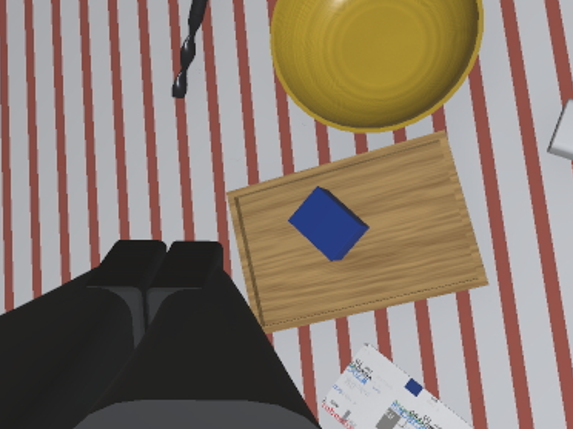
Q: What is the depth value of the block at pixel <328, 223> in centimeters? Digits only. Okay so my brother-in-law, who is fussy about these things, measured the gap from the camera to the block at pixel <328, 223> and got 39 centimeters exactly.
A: 39
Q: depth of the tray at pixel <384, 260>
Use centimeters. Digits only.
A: 40.8
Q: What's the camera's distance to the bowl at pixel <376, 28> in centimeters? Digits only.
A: 41.6
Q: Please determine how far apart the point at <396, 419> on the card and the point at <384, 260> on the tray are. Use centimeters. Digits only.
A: 10.4
